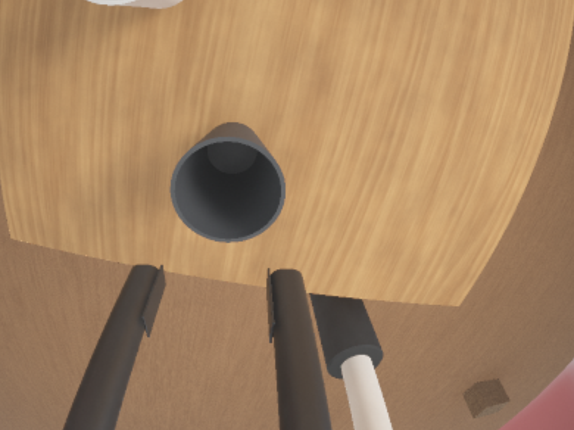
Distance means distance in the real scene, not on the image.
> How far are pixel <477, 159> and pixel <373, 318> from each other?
51.9 inches
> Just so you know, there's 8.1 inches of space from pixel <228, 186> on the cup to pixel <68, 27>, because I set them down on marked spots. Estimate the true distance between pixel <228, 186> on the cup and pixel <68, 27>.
8.1 inches
